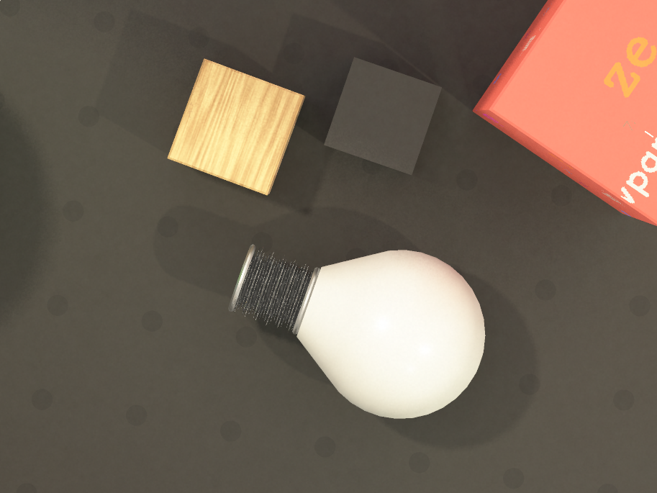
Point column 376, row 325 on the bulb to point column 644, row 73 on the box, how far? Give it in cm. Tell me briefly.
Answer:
Close to 16.8 centimetres.
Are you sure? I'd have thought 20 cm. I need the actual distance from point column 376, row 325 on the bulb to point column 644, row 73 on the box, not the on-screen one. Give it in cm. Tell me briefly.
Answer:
Roughly 16.8 centimetres.
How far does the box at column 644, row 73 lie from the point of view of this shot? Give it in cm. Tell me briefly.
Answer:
113 centimetres from the camera.
